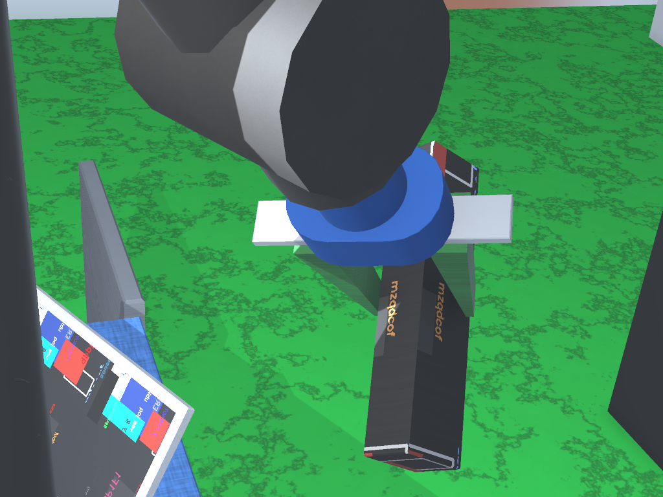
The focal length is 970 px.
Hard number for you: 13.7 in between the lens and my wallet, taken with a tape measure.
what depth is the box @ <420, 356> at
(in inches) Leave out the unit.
21.5
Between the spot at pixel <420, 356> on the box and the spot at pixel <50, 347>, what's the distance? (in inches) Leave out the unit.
16.1
